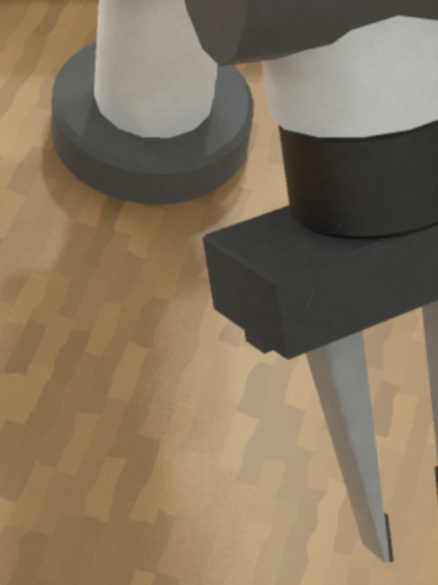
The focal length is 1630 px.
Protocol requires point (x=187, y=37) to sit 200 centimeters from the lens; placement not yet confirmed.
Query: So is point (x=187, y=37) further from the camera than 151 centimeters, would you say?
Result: No.
